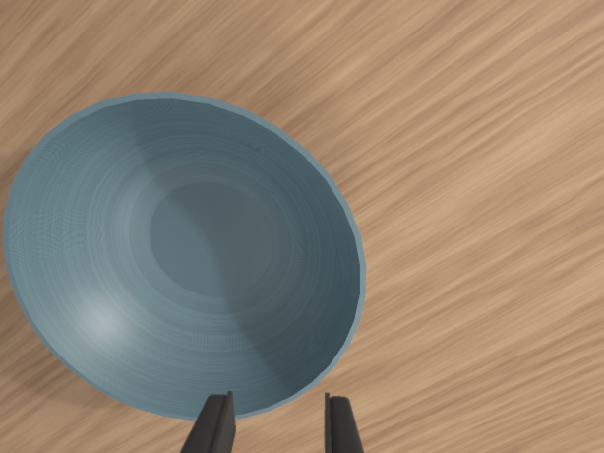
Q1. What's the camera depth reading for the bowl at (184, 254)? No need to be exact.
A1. 26 cm

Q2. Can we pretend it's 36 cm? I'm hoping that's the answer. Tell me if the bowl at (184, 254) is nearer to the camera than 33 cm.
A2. yes

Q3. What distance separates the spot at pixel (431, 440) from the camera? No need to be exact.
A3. 31 cm

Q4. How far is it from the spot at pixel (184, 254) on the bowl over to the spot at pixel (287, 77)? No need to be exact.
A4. 13 cm

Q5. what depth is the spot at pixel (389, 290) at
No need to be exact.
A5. 27 cm

